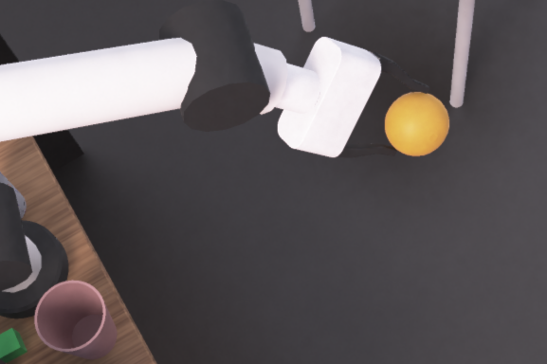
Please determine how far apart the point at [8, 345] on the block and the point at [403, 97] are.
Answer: Around 0.57 m.
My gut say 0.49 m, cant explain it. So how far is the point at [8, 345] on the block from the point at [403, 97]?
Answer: I'd say 0.57 m.
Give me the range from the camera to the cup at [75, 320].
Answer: Somewhere near 1.28 m.
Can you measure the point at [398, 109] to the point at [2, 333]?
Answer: Close to 0.56 m.
